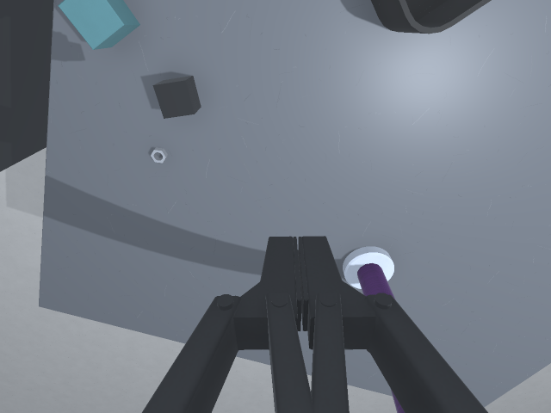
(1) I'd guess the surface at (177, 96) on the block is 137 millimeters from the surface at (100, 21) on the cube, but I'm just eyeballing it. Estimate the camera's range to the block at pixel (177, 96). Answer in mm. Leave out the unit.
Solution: 373
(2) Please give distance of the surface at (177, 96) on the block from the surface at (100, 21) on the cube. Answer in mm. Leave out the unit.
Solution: 105
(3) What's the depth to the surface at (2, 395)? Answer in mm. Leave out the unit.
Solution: 1980
